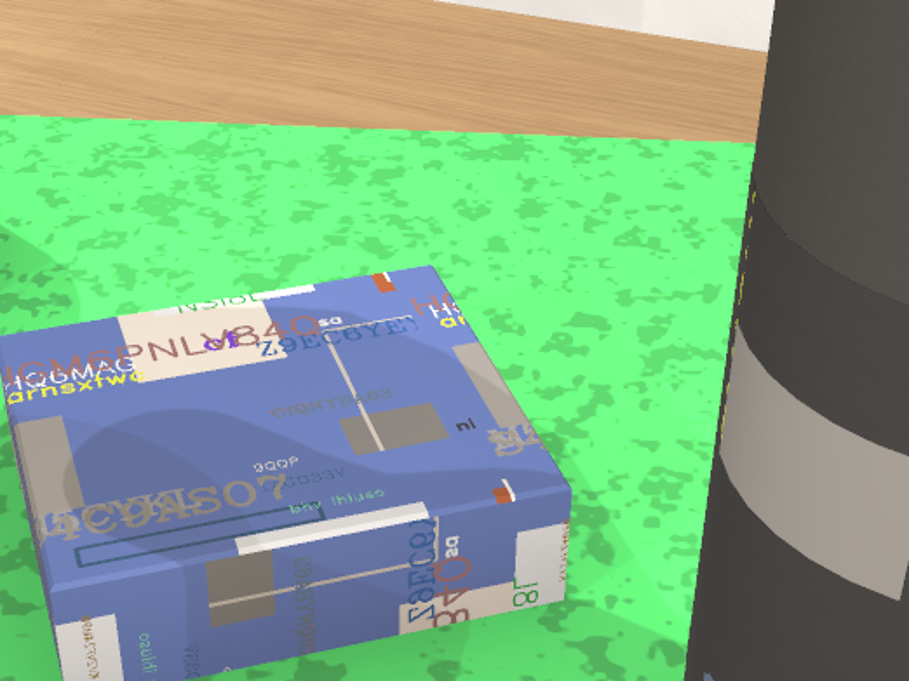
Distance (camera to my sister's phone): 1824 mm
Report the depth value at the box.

about 292 mm

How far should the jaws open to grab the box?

about 87 mm

